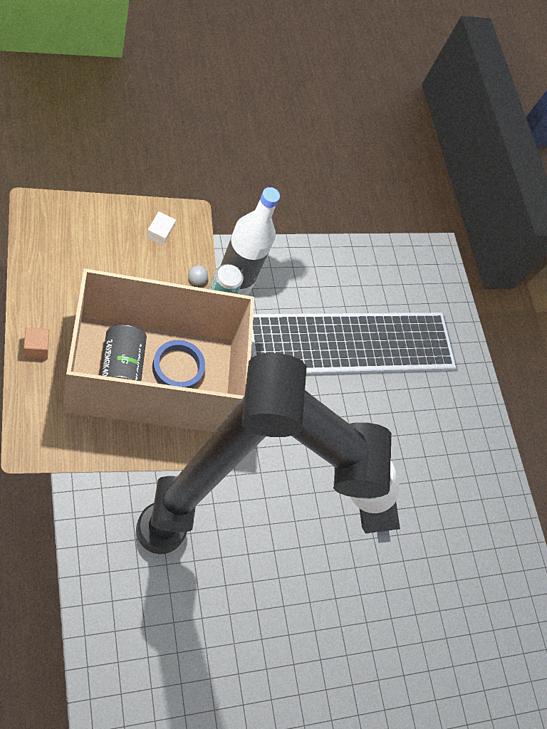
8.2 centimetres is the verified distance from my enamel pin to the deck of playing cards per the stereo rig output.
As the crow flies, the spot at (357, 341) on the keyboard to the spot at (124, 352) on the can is 48 centimetres.
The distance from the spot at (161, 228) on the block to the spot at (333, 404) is 49 centimetres.
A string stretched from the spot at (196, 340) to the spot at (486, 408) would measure 61 centimetres.
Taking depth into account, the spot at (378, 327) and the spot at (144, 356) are 48 centimetres apart.
